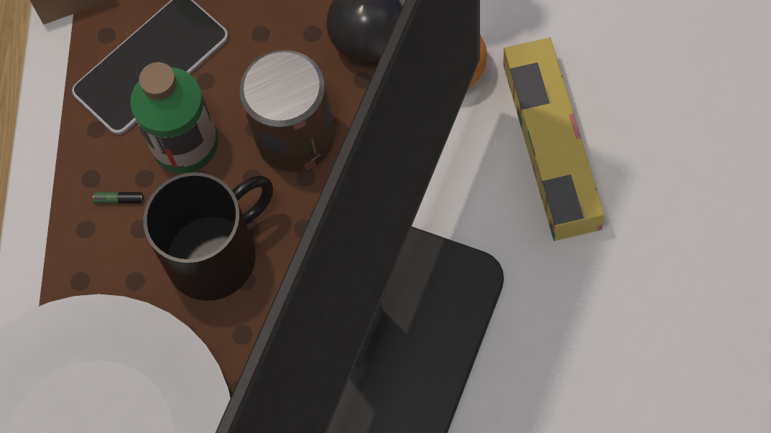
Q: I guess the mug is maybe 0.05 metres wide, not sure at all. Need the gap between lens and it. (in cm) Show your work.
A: Actual size ≈ 9.1 cm
Edges: (145, 233), (251, 239)
Size in pixels = √((251 − 145)² + (239 − 233)²) = 106 px
Focal length ≈ 1570 px
Depth = focal length × actual size ÷ size in pixels = 1570 × 9.1 ÷ 106 = 134.8 cm
